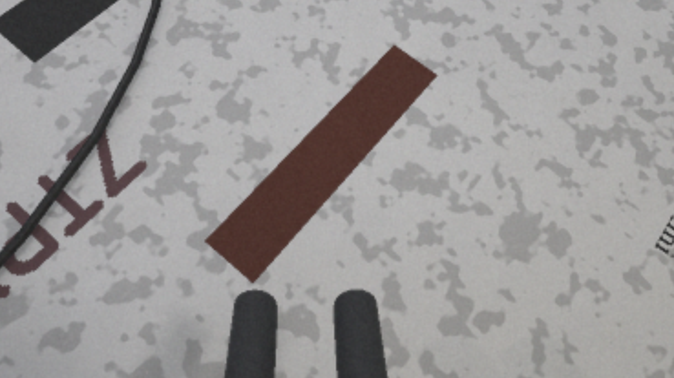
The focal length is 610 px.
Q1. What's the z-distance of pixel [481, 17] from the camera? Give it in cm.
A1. 21.7

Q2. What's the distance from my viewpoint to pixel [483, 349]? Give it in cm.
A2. 17.2

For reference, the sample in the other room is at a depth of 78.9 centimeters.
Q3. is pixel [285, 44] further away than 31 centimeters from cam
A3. no

